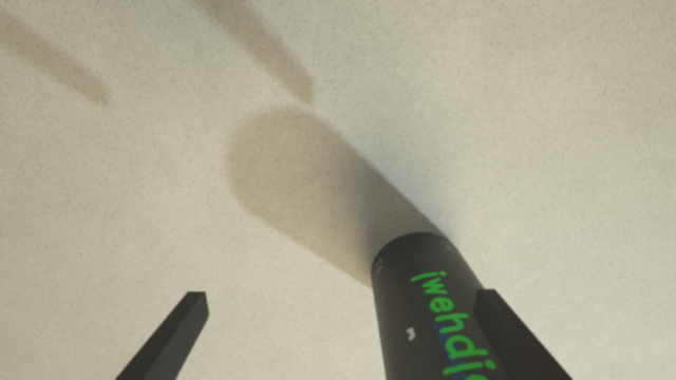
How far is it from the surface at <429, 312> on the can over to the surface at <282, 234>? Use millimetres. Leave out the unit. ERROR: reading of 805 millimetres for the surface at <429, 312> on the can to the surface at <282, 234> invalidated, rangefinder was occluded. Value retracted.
113

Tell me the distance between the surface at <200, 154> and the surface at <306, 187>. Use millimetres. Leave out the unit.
71

